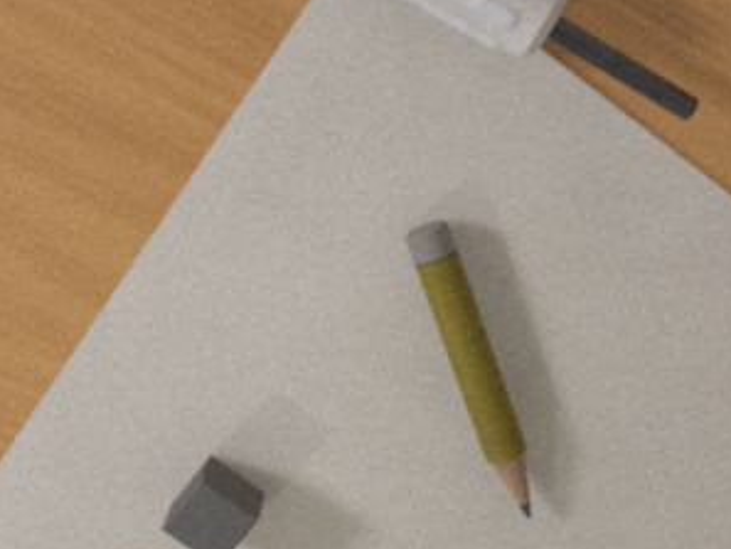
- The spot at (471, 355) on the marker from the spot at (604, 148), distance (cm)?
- 7 cm
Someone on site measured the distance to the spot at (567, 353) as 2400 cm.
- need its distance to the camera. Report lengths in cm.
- 2400 cm can't be right. It looks like about 34.6 cm.
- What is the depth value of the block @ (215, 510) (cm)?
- 33.6 cm
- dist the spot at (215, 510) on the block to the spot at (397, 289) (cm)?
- 8.4 cm
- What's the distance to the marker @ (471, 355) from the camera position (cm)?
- 33.3 cm
